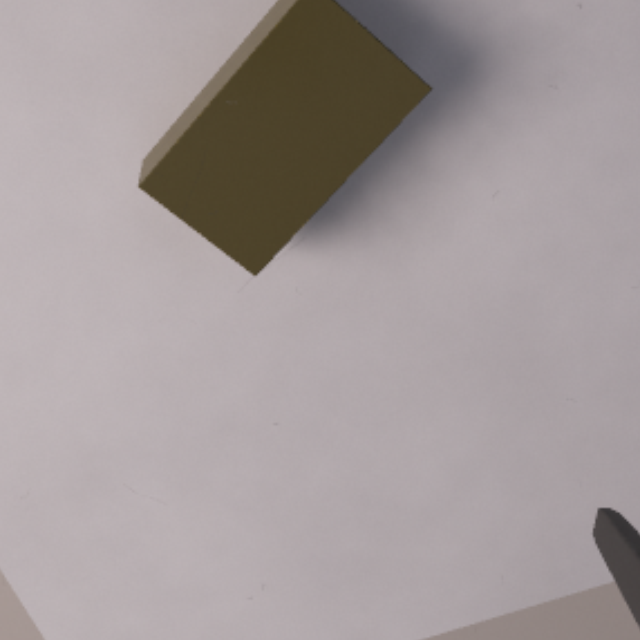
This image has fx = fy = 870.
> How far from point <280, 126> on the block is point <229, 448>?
Roughly 12.1 cm
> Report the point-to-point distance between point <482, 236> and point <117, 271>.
Roughly 11.2 cm
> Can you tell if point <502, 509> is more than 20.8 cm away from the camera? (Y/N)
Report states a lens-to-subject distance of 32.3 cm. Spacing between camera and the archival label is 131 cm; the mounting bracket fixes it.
Y
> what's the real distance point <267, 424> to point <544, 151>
Roughly 12.3 cm
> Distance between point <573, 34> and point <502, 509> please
Roughly 16.4 cm
